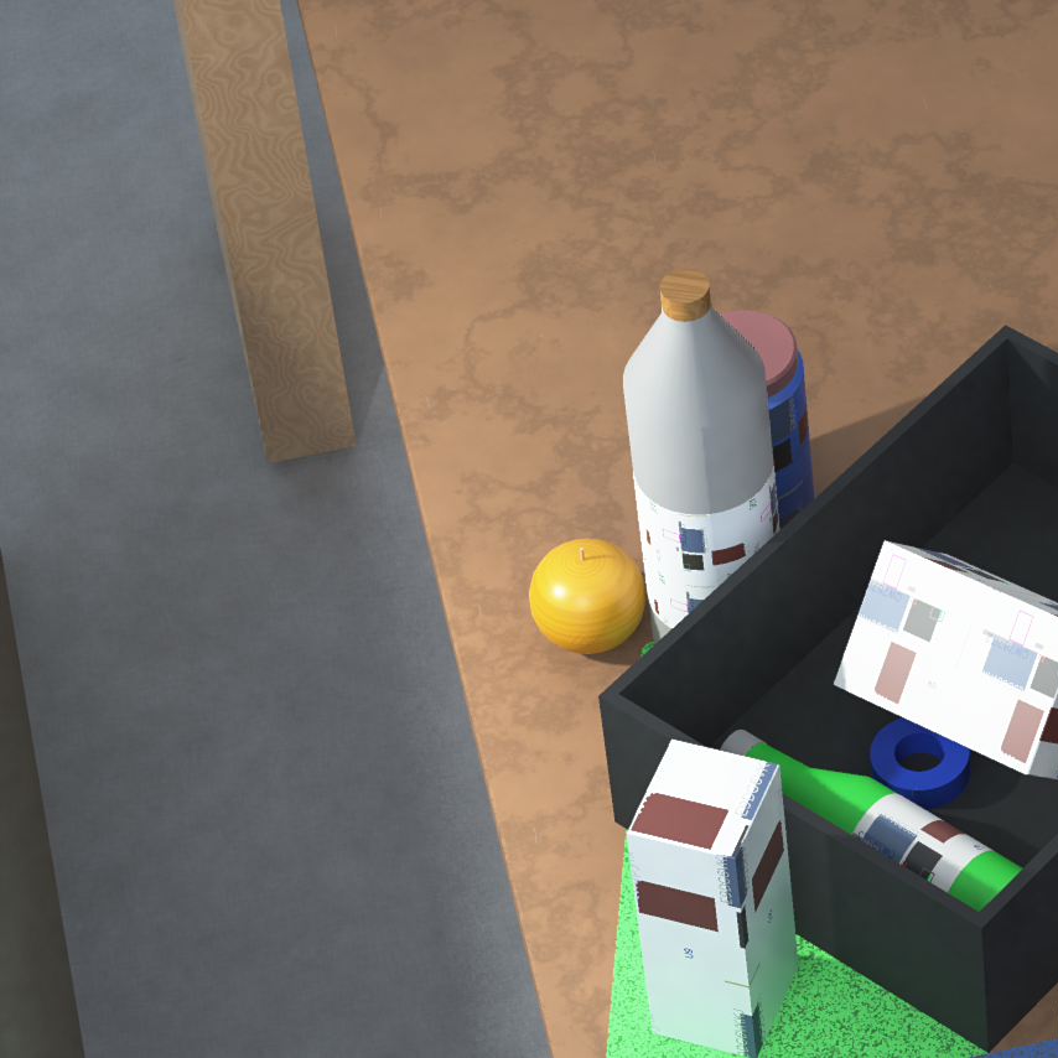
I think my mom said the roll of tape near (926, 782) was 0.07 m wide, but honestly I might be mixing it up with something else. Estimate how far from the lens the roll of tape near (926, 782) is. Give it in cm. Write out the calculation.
True size ≈ 6.6 cm
Endpoints: (872, 744), (966, 787)
Size in the image = √((966 − 872)² + (787 − 744)²) = 103 px
Focal length ≈ 5400 px
Depth = focal length × true size ÷ size in the image = 5400 × 6.6 ÷ 103 = 346.0 cm
